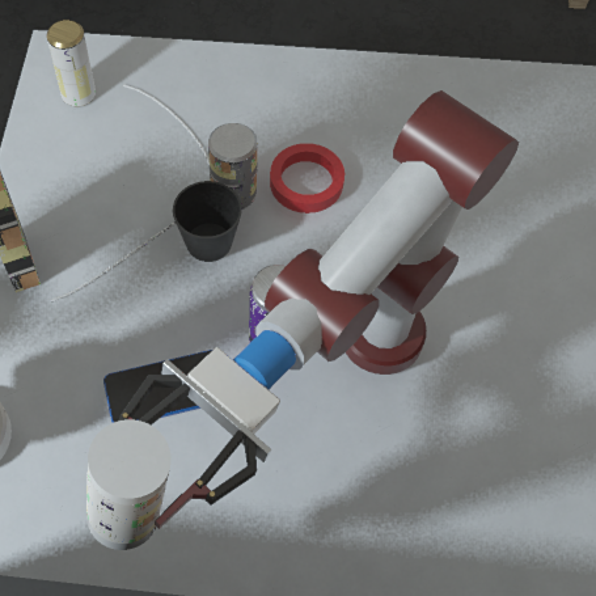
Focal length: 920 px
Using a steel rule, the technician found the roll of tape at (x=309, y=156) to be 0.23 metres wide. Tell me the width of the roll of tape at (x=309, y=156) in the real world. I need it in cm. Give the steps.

True size ≈ 23.0 cm (your figure)
So the width is 23.0 cm.
